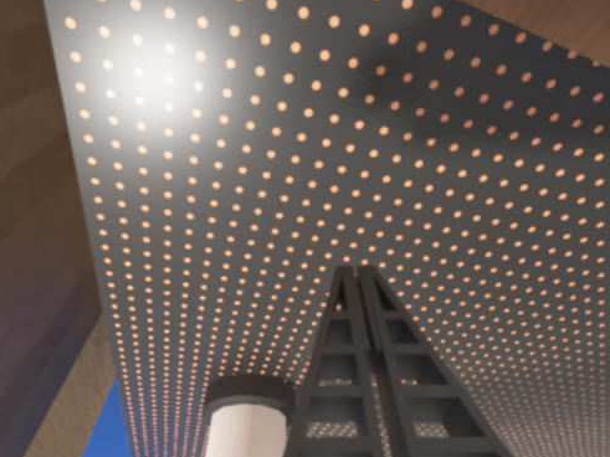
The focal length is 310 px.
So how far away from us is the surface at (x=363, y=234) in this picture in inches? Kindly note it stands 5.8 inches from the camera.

5.8

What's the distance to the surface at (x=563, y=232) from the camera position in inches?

6

